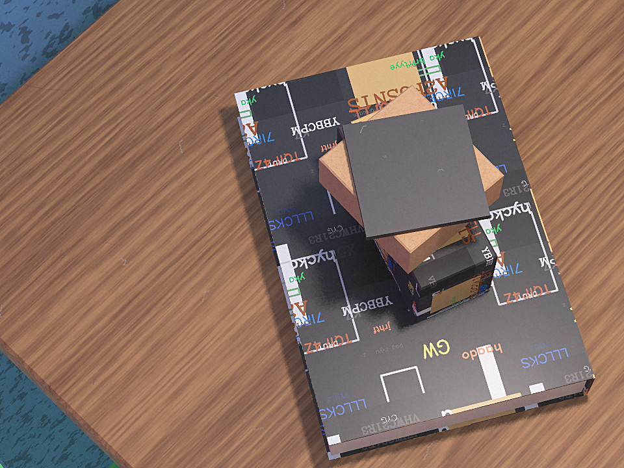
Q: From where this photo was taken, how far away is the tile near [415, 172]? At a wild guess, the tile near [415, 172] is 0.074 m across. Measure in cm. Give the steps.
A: Actual span ≈ 5.7 cm
Edge pixels: (354, 182), (476, 161)
Span in pixels = √((476 - 354)² + (182 - 161)²) = 124 px
Focal length ≈ 1670 px
Distance from the camera = focal length × actual span / span in pixels = 1670 × 5.7 / 124 = 76.8 cm
